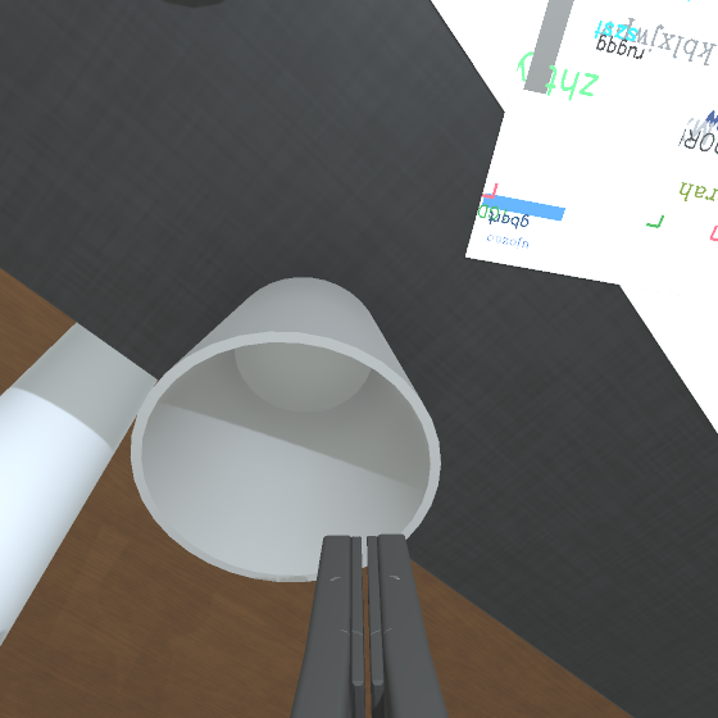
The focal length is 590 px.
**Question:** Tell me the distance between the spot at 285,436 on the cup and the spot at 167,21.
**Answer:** About 0.151 metres.

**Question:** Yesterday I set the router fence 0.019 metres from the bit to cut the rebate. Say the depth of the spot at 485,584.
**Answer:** About 0.304 metres.

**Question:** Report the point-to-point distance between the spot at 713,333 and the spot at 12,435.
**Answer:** About 0.385 metres.

